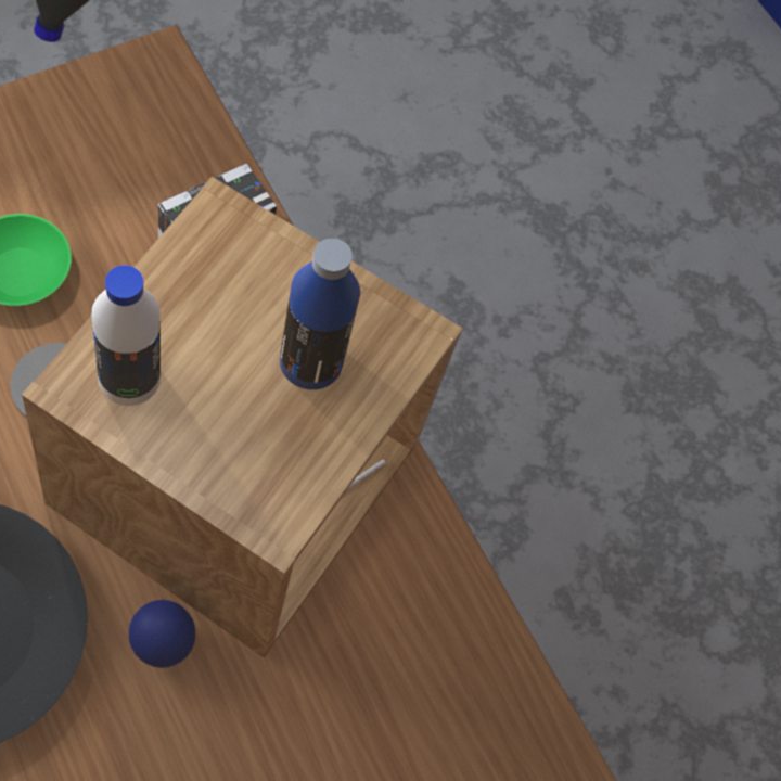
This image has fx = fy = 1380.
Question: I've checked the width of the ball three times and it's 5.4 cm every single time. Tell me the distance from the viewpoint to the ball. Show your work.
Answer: Actual span = 5.4 cm (from the question)
Endpoints: (128, 634), (195, 634)
Span in the image = 195 - 128 = 67 px
Depth = focal length * actual span / span in the image = 1380 * 5.4 / 67 = 111.2 cm
